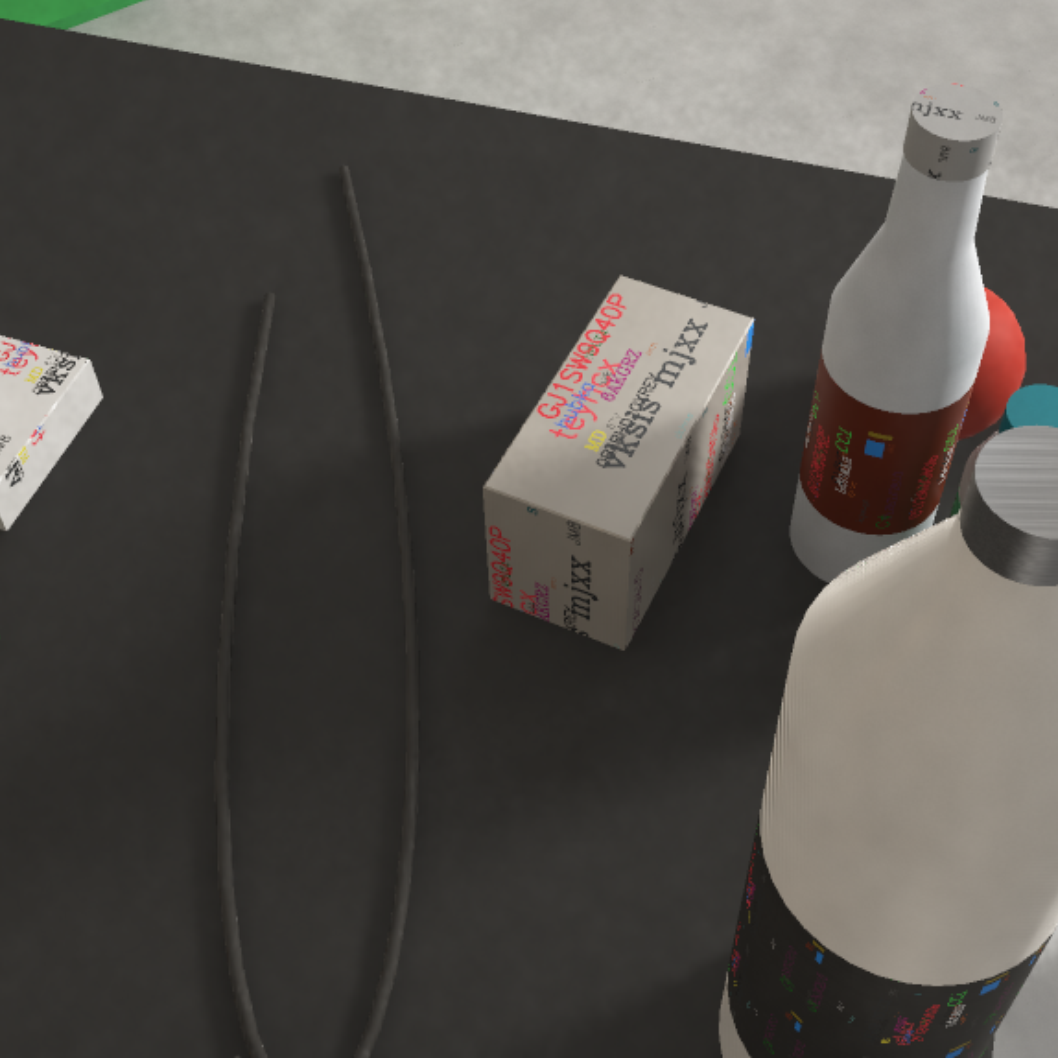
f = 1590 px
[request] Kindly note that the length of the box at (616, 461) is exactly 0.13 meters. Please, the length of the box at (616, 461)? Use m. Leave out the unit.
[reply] 0.13
